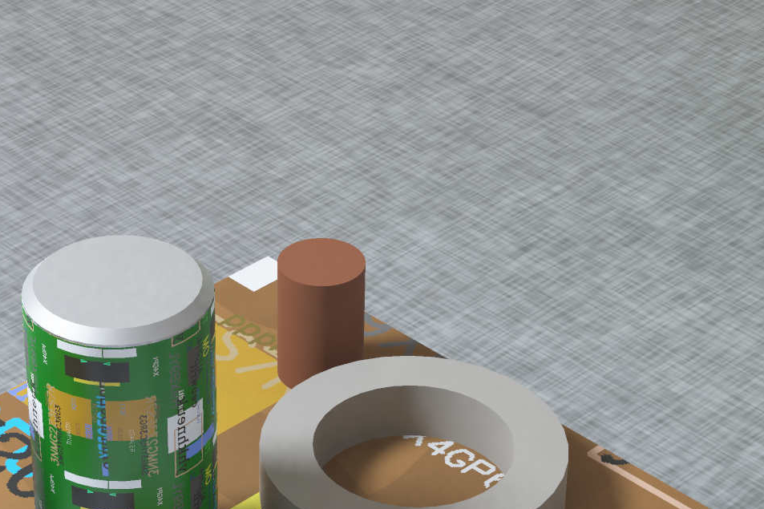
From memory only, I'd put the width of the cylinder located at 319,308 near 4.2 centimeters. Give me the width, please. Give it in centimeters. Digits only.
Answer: 3.4
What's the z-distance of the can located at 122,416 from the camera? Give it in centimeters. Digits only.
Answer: 91.1
